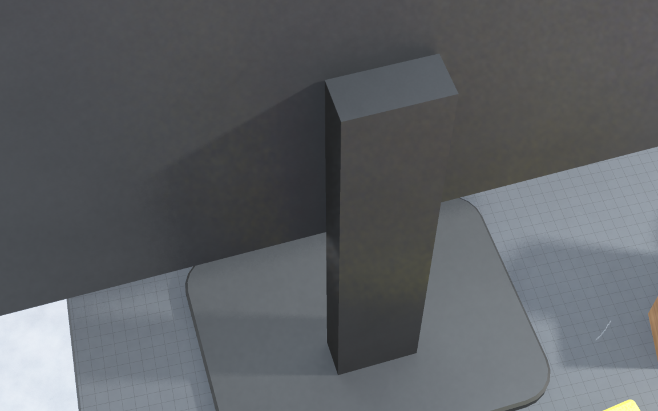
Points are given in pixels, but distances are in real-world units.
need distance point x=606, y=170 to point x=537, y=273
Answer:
109 millimeters.
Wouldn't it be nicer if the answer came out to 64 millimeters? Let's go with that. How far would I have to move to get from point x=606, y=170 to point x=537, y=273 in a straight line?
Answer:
109 millimeters.
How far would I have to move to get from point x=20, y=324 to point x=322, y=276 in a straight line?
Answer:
928 millimeters.
